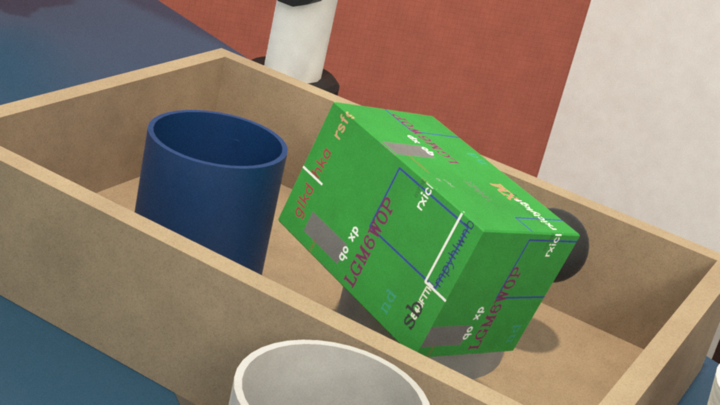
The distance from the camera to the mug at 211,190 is 24.5 inches.
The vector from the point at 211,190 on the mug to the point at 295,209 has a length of 1.9 inches.
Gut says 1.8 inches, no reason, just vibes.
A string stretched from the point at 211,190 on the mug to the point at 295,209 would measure 1.9 inches.
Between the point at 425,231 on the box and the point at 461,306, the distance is 1.5 inches.
